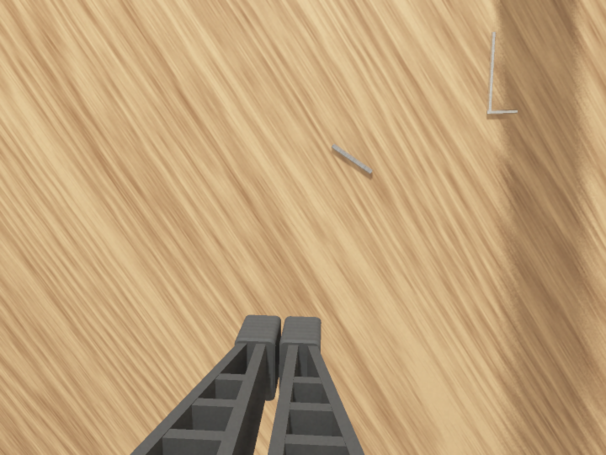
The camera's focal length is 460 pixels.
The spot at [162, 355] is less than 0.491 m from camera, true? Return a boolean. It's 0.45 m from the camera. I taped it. true
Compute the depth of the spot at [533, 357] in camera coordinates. 0.405 m.
